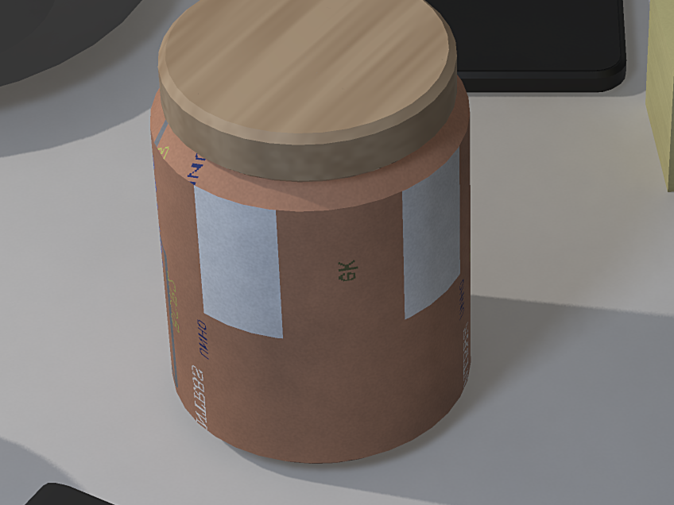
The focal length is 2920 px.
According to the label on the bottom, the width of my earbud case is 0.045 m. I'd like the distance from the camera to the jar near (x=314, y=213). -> About 0.716 m
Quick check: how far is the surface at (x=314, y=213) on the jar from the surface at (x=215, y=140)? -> About 0.03 m
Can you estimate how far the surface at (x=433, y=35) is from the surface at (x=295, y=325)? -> About 0.081 m
